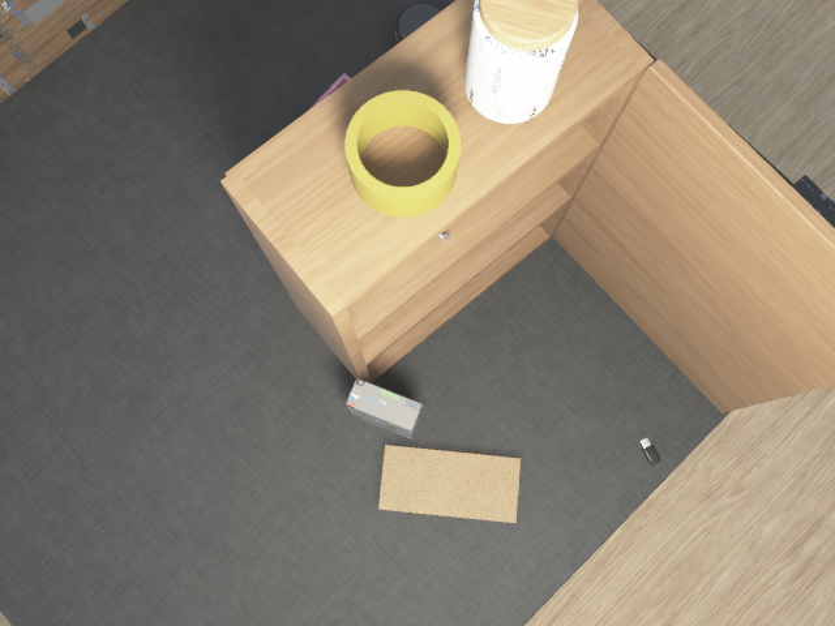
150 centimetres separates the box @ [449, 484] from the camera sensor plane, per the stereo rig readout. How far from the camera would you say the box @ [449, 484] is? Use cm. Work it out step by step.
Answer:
Depth ~ 150.0 cm (as stated)
No estimate is needed, so the answer is 150.0 cm.
